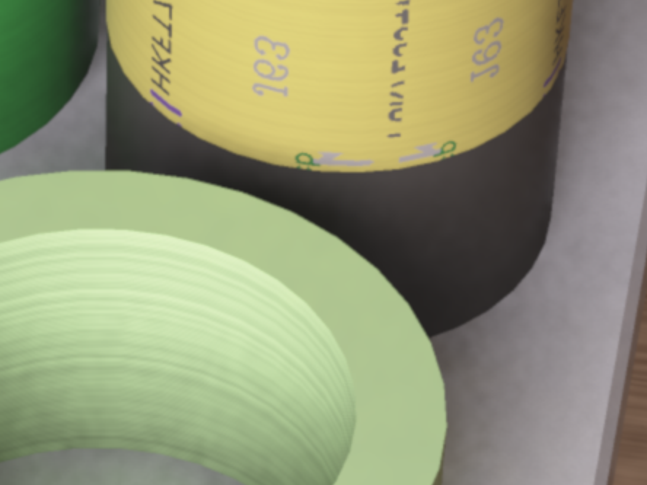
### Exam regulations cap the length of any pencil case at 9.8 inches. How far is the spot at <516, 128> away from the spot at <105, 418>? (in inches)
3.2

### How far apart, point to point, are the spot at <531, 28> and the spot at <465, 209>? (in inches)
1.3

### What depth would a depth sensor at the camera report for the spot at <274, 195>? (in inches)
31.8

